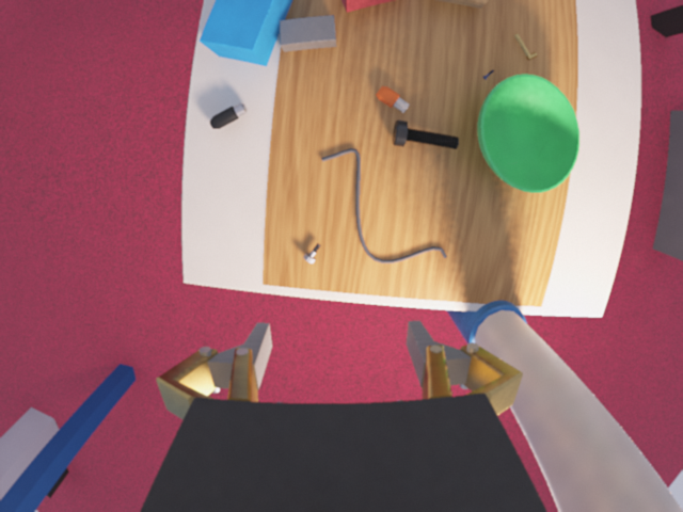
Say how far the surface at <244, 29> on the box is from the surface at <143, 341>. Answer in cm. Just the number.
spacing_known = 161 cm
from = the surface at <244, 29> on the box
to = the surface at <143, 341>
161
